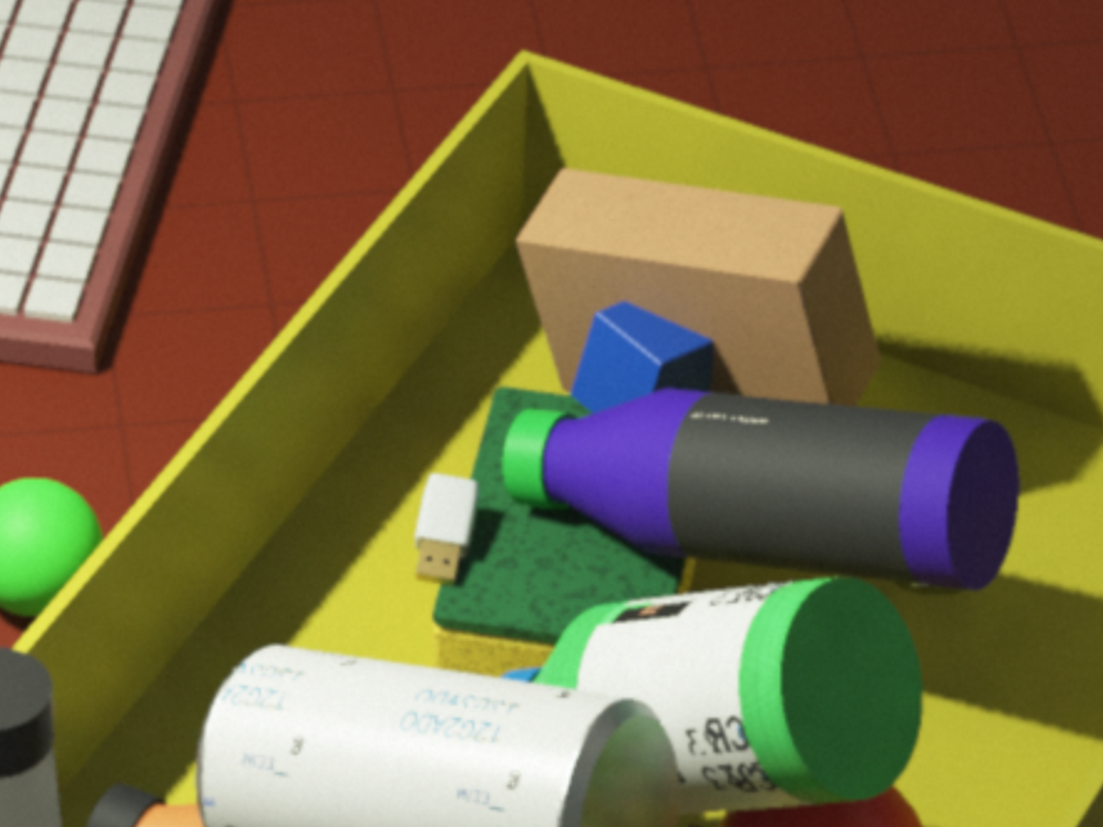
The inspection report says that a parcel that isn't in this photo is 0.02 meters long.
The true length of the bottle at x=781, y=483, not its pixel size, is 0.16 meters.
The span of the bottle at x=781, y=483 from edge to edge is 0.05 meters.
